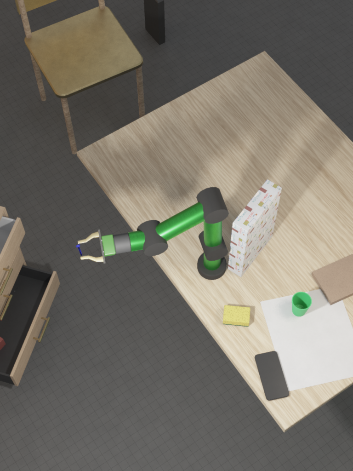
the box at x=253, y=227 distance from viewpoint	2.5 m
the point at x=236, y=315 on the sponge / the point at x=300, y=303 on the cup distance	0.2 m
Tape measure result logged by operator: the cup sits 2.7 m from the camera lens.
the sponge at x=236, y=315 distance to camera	2.7 m
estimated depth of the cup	2.7 m
